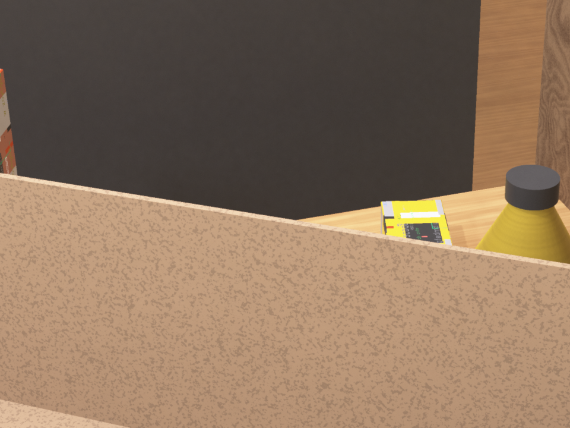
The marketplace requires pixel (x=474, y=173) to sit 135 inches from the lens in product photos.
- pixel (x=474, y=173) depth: 116 inches
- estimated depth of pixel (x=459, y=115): 52 inches
